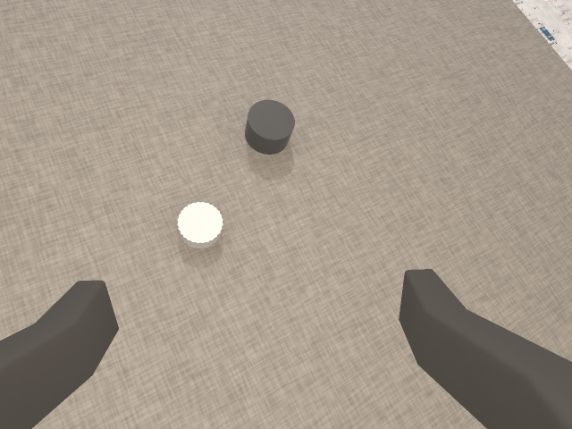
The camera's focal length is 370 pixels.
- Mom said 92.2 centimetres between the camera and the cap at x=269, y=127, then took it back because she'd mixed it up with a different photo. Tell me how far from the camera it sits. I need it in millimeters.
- 339 mm
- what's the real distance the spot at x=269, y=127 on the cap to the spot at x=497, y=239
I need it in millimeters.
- 258 mm
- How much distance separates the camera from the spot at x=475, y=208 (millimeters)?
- 388 mm
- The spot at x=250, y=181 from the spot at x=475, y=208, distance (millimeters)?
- 236 mm
